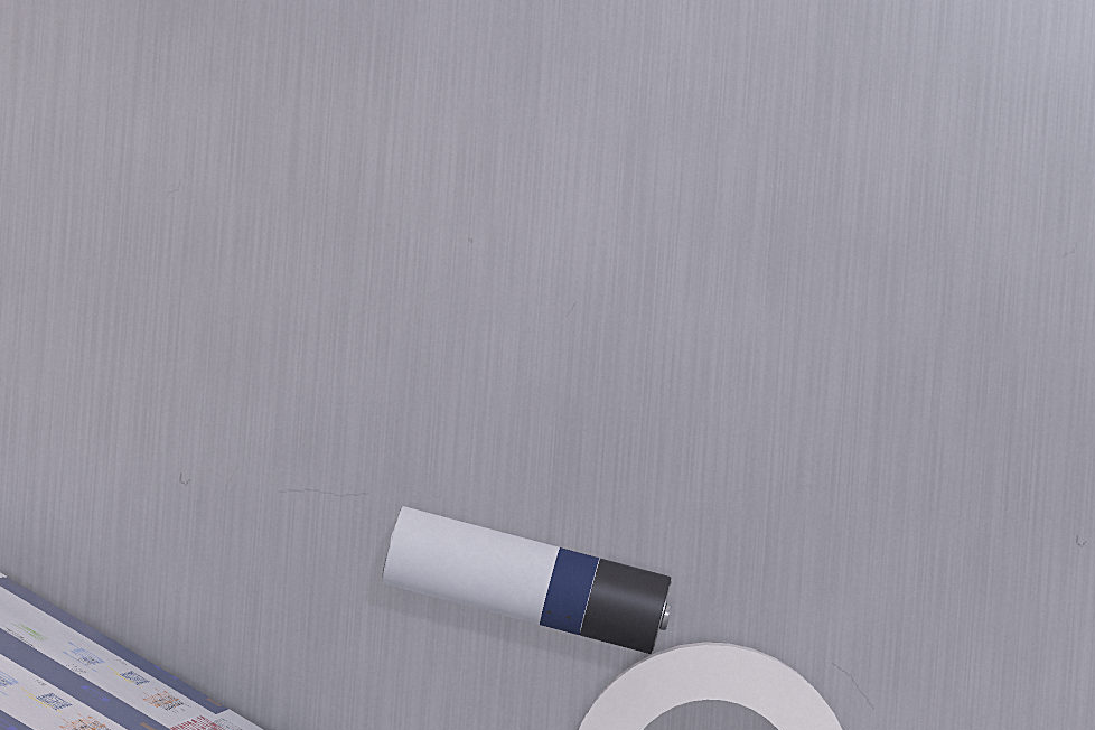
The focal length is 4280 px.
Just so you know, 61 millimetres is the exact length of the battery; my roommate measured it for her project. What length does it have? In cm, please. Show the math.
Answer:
Real size ≈ 6.1 cm (your figure)
So the length is 6.1 cm.
